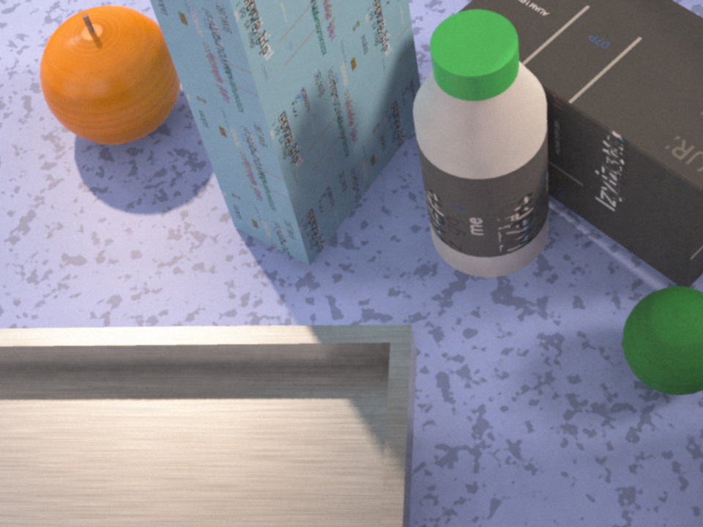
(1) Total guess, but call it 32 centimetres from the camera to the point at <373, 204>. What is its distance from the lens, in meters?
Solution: ~0.566 m.
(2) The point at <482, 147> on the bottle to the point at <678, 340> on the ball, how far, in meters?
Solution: ~0.097 m.
